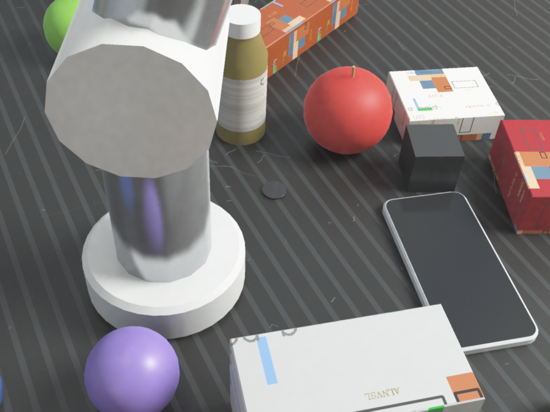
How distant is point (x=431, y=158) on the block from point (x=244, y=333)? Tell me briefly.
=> Looks like 20.6cm.
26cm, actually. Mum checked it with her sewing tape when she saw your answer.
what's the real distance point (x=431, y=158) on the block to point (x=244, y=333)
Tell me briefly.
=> Straight line: 26cm.
